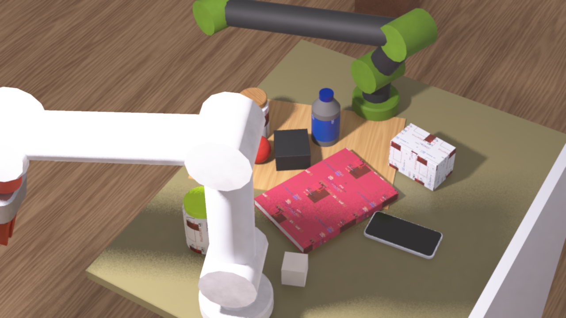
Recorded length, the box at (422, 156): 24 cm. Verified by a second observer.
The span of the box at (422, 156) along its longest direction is 24 cm.
